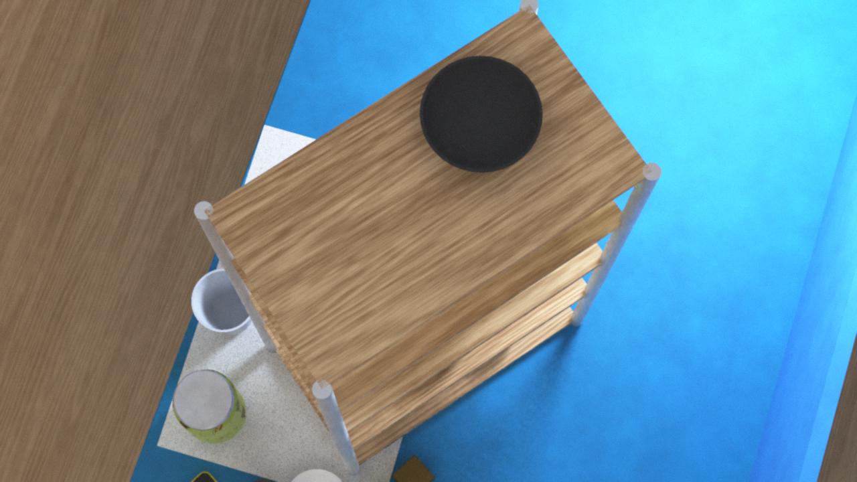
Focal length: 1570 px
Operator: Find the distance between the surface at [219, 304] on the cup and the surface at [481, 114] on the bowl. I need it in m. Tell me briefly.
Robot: About 0.81 meters.
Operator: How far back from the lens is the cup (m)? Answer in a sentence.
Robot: I'd say 2.21 meters.
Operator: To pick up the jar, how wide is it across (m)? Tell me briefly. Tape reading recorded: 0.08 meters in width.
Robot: 0.08 meters
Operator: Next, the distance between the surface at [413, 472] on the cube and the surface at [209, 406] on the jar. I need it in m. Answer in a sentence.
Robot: It comes to 0.28 meters.
